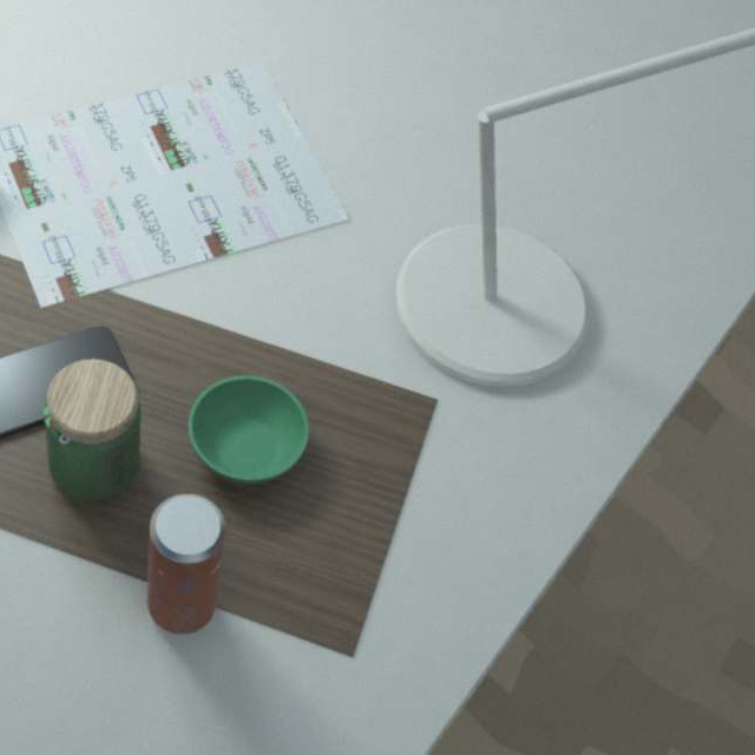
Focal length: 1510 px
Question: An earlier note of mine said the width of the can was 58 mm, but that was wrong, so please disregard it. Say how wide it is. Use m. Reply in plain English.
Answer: The can has a width of 0.051 meters.

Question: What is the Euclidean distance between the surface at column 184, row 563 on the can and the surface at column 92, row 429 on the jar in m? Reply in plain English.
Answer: The surface at column 184, row 563 on the can and the surface at column 92, row 429 on the jar are 0.138 meters apart.

